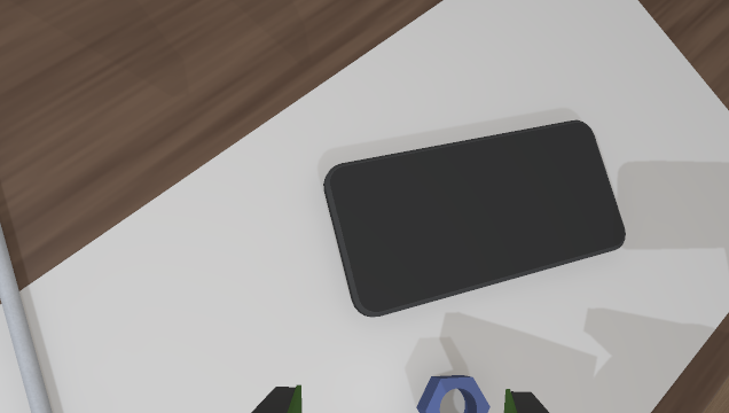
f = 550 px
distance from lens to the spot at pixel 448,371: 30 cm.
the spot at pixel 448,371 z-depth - 30 cm.
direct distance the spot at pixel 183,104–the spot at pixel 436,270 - 16.2 cm.
